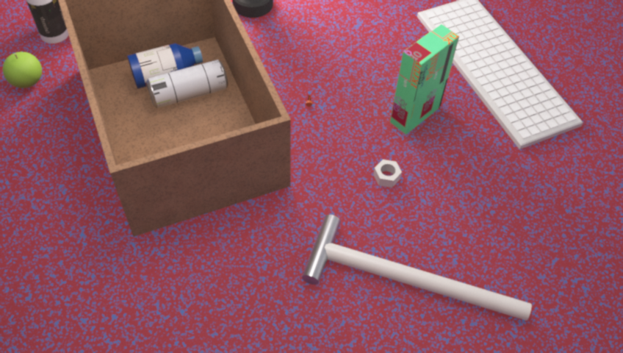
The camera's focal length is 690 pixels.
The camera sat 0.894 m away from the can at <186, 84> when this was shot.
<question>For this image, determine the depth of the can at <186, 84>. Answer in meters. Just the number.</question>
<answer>0.894</answer>
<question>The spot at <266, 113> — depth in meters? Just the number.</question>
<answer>0.82</answer>
